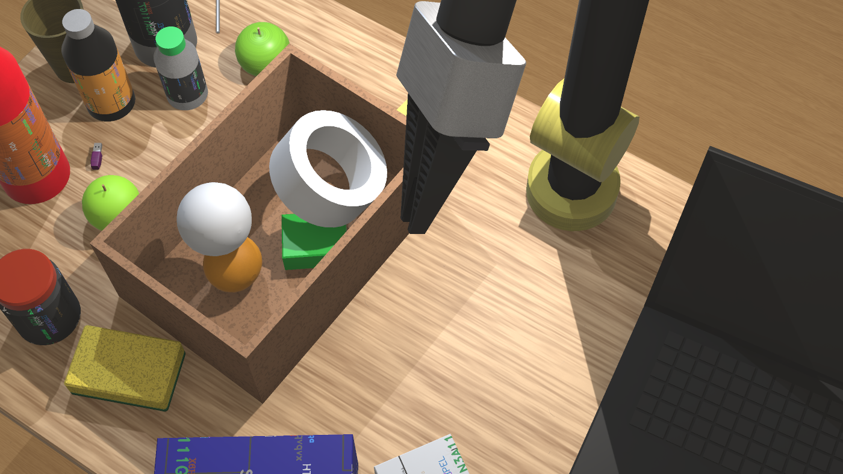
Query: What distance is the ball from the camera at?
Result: 112.9 centimeters
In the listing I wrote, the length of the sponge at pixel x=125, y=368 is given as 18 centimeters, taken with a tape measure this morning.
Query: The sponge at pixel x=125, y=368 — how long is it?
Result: 18 centimeters
